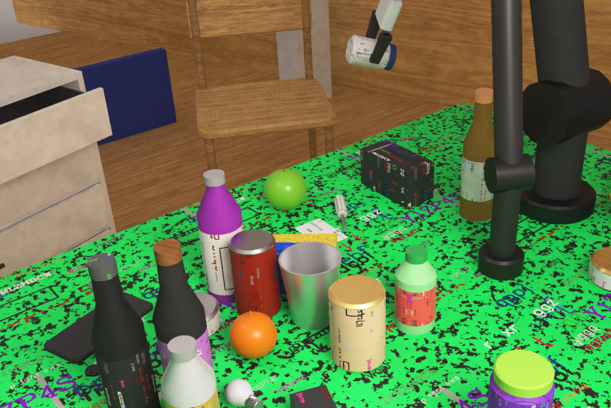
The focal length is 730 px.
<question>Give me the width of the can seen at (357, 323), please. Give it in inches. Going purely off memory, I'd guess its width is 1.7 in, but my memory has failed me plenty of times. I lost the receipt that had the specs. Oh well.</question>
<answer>2.8 in</answer>
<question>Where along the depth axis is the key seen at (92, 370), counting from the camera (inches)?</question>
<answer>38.6 in</answer>
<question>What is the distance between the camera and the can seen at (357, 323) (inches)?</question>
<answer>36.1 in</answer>
